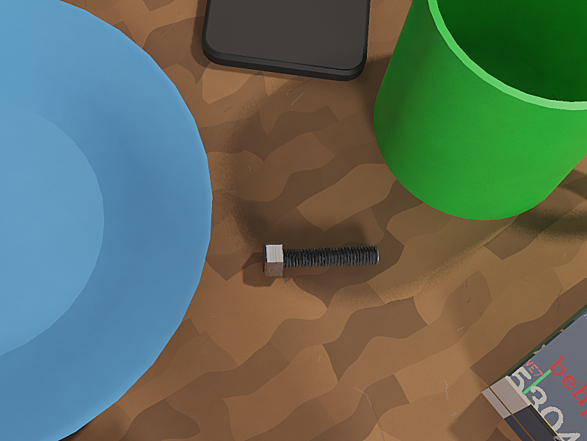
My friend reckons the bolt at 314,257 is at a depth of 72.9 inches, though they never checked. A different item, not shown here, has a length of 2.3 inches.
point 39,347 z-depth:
12.5 inches
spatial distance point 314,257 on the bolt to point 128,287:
2.9 inches
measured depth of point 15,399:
11.9 inches
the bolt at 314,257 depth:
13.4 inches
